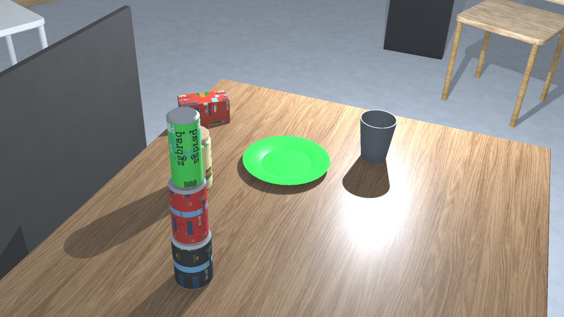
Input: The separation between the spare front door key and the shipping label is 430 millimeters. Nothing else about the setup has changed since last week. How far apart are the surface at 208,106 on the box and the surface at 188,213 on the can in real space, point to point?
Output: 612 millimeters
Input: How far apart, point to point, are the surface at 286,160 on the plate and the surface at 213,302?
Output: 488 millimeters
